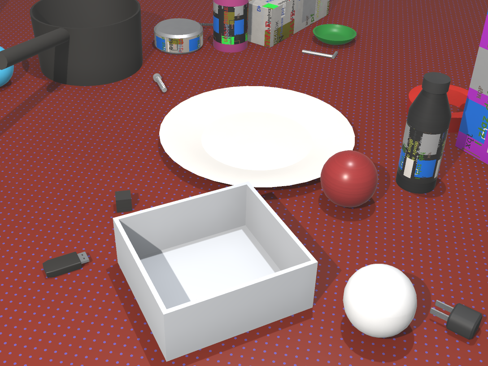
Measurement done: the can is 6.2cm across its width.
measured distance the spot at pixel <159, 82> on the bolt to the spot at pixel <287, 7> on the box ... 22cm.
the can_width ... 6.2cm.
